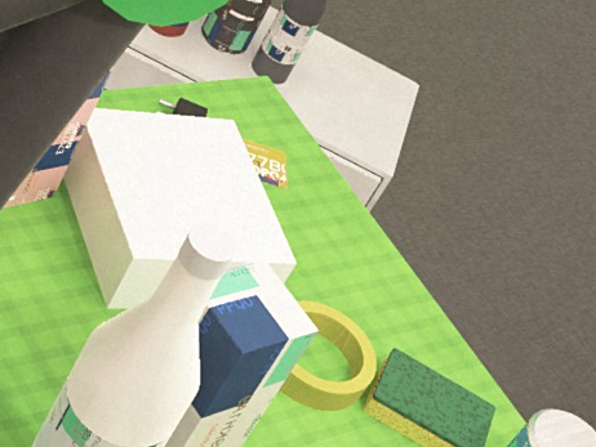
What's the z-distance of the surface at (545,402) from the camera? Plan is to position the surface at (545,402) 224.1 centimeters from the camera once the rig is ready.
about 279.8 centimeters

